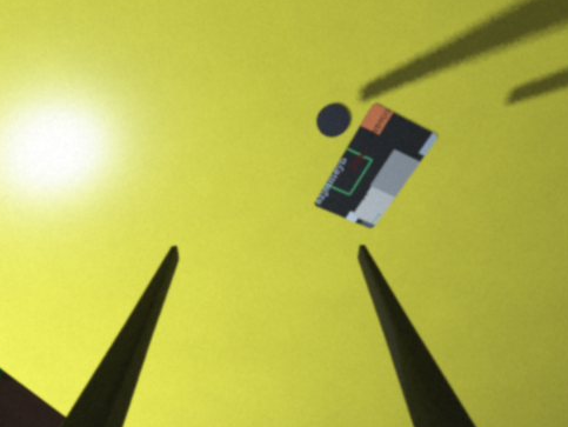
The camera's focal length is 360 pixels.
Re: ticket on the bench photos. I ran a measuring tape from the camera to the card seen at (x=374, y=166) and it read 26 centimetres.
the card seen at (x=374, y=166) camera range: 26 centimetres
